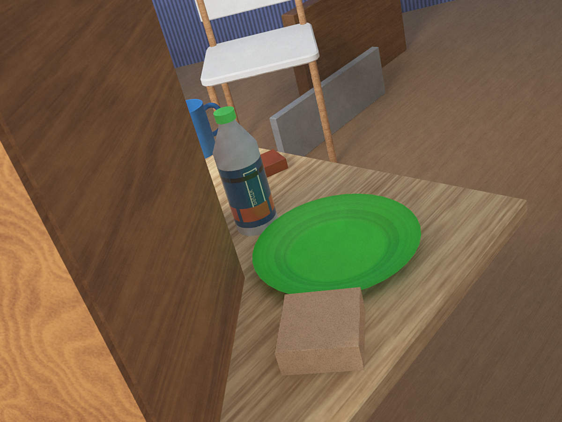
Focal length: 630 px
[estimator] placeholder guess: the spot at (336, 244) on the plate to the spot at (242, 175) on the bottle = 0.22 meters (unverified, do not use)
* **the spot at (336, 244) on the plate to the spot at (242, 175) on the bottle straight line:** 0.167 meters.
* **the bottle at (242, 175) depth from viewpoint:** 0.911 meters.
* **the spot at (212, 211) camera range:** 0.781 meters.
